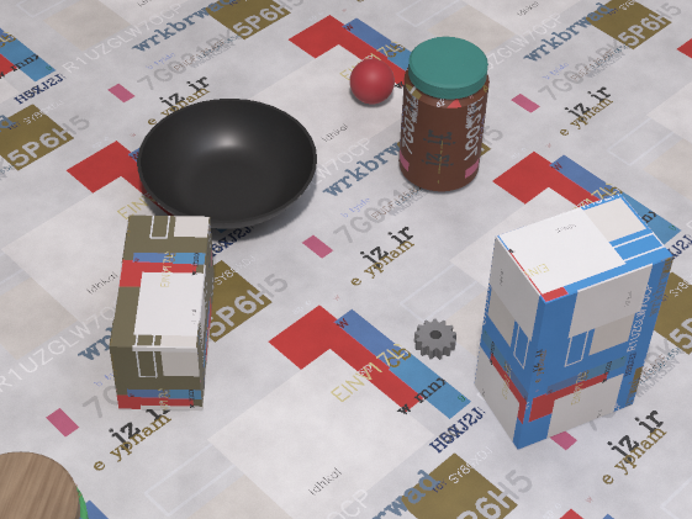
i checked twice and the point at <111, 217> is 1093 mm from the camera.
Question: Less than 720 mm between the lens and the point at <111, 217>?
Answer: No.

